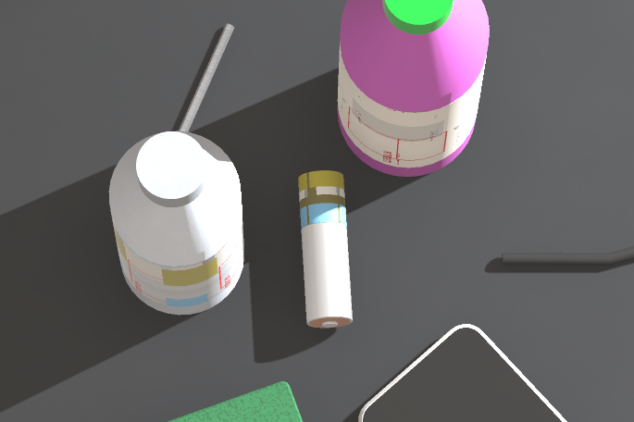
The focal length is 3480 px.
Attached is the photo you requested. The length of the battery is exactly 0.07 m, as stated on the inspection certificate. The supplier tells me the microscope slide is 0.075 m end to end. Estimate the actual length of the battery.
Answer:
0.07 m
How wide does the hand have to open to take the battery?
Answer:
Approx. 0.02 m
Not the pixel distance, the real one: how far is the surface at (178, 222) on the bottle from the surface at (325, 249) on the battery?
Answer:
Approx. 0.11 m
